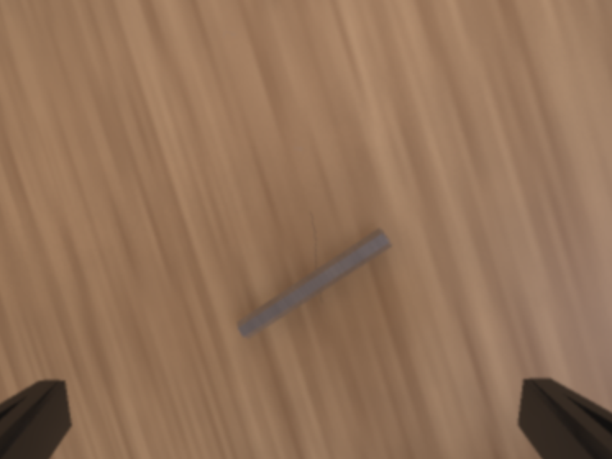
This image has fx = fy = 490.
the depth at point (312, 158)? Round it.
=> Point (312, 158) sits about 14 centimeters away.
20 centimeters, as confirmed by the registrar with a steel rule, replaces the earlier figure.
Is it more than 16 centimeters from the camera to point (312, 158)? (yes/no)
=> Yes
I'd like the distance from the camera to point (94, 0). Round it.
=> 21 centimeters.
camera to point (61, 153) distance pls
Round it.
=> Depth: 22 centimeters.
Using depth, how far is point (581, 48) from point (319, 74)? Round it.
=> It comes to 9 centimeters.
